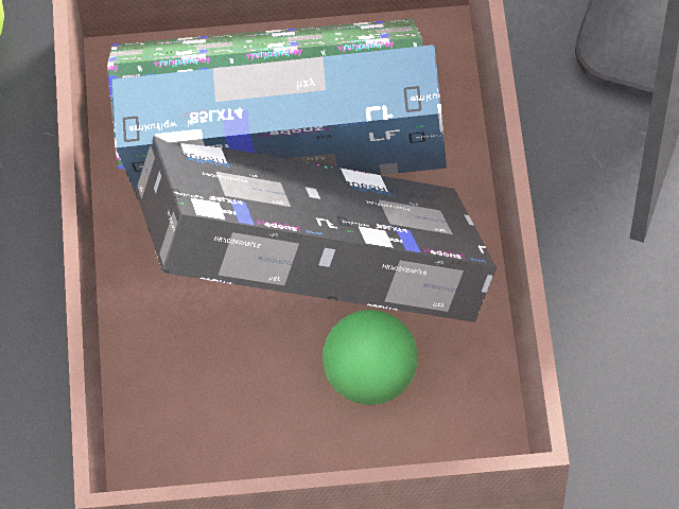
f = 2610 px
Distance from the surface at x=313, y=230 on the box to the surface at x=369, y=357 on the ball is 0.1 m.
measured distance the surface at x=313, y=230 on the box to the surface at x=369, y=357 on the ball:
0.1 m.
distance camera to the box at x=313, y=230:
1.3 m.
